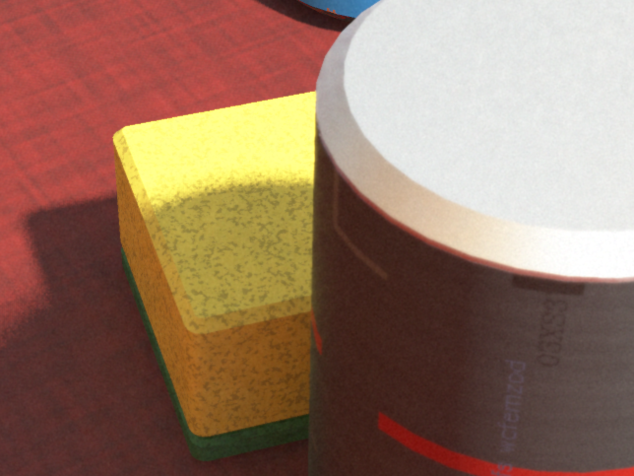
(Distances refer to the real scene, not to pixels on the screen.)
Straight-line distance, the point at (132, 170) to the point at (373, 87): 4 in.
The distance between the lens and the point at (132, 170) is 14 in.
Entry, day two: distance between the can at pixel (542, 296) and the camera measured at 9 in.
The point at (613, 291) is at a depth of 9 in.
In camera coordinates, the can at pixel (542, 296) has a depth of 9 in.
